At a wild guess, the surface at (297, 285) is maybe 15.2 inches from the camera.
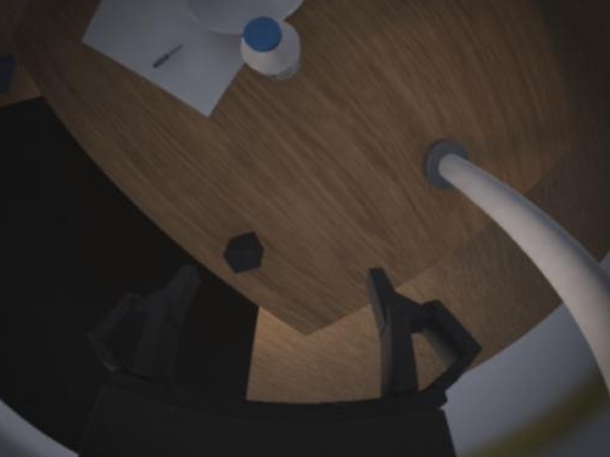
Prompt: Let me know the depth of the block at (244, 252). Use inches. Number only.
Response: 15.5

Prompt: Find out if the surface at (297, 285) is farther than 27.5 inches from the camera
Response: no

